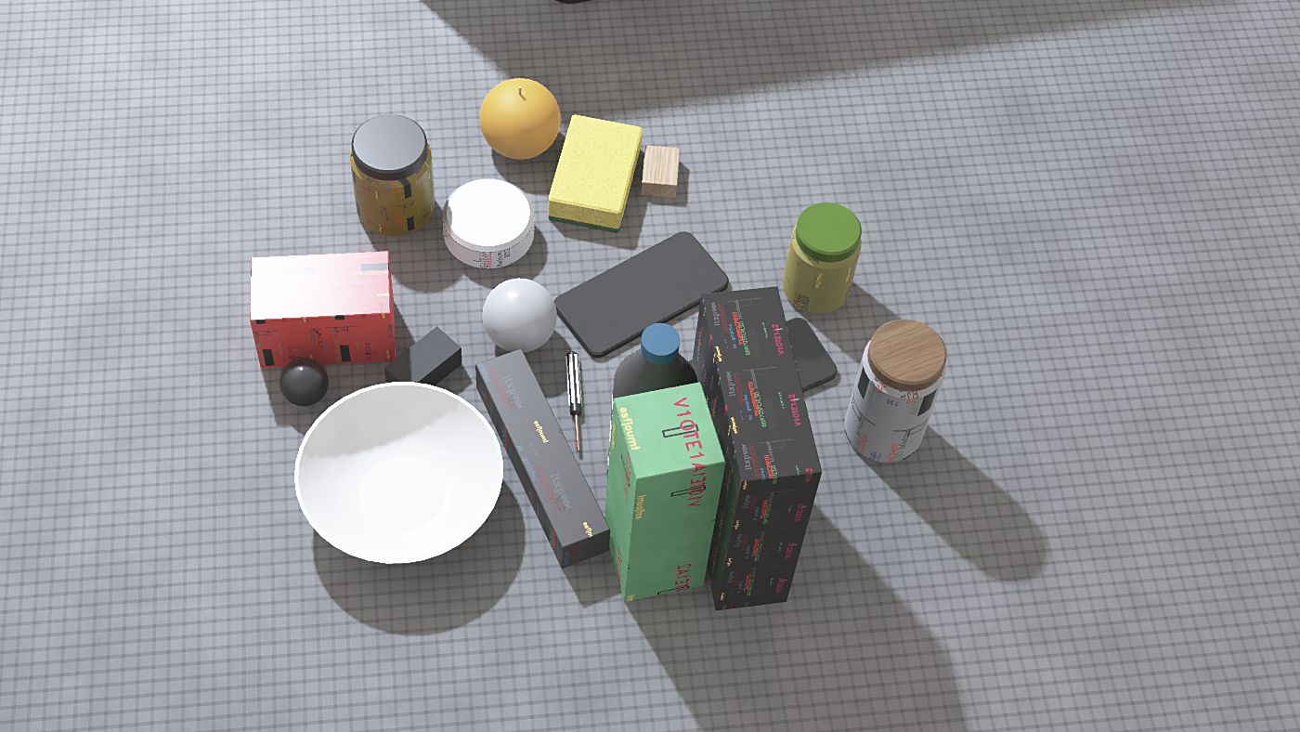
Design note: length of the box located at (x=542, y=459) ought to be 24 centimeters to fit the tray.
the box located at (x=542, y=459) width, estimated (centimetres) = 5
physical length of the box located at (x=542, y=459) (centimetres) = 20
